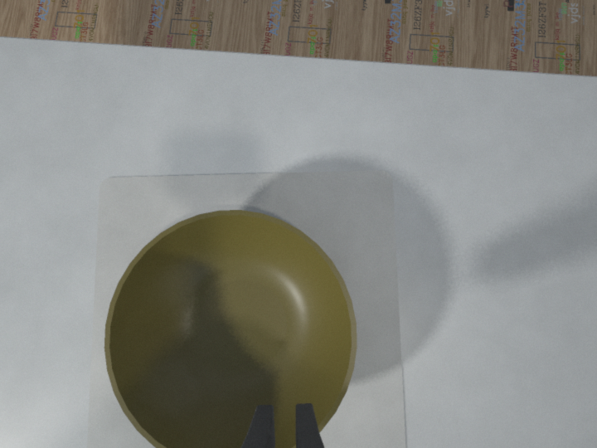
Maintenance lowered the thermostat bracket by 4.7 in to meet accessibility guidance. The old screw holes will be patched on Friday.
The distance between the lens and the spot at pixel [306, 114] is 10.4 in.
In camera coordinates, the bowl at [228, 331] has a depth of 9.6 in.
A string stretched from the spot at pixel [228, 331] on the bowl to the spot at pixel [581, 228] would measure 9.6 in.
